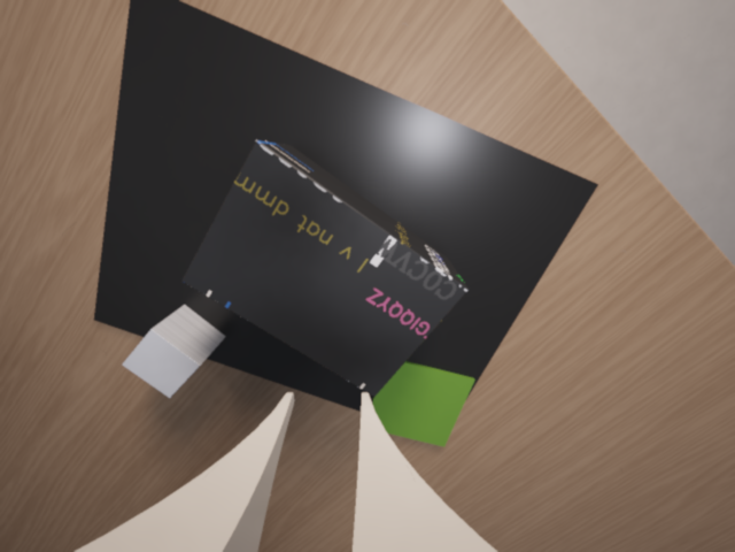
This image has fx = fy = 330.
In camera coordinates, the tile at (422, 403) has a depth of 30.5cm.
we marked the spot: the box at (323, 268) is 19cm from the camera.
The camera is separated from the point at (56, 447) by 34.3cm.
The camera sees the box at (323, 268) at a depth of 19cm.
